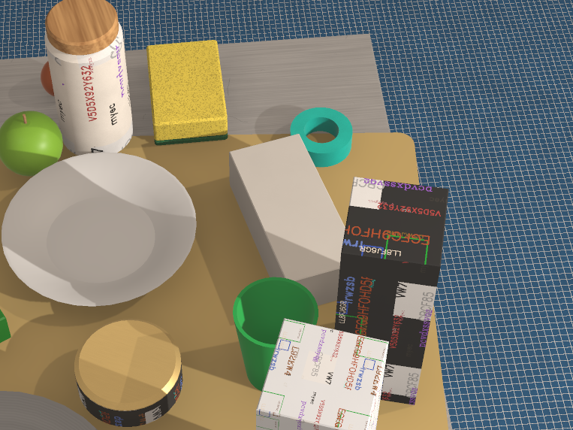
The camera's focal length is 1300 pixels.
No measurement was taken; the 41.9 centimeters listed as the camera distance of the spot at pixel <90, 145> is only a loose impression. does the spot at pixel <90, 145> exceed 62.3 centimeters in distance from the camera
Yes
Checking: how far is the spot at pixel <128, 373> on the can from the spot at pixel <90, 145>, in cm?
The direct distance between the spot at pixel <128, 373> on the can and the spot at pixel <90, 145> works out to 25.4 centimeters.
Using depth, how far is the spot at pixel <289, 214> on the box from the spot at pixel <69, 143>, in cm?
Going straight from the spot at pixel <289, 214> on the box to the spot at pixel <69, 143> covers 22.8 centimeters.
